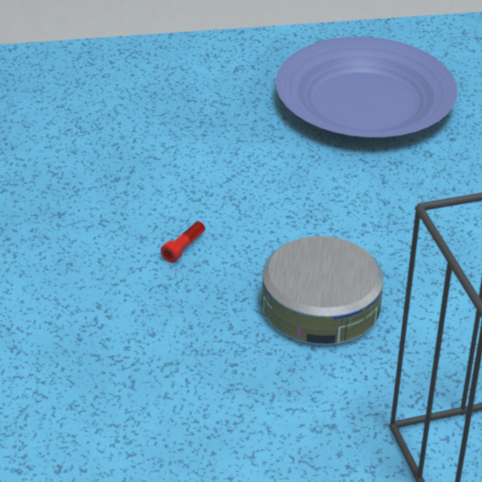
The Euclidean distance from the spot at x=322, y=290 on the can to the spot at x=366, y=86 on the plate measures 30.7 cm.
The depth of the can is 99.8 cm.
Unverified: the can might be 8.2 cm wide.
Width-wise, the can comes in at 8.3 cm.
